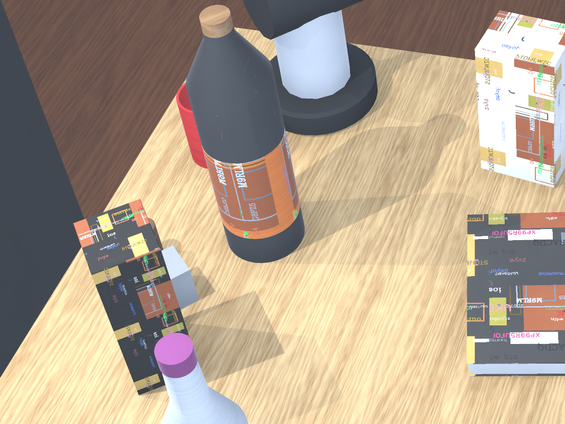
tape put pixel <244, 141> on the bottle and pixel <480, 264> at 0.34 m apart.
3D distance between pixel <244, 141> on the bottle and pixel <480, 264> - 0.34 m
